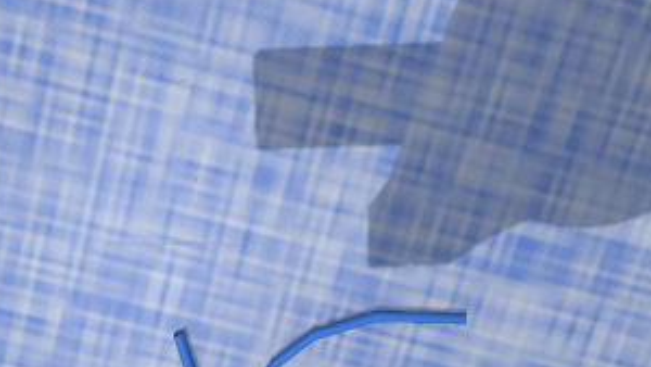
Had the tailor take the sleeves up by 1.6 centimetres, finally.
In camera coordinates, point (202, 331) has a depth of 15.6 centimetres.
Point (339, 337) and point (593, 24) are 10.3 centimetres apart.
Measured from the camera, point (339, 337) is 15.9 centimetres away.
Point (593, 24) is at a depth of 14.6 centimetres.
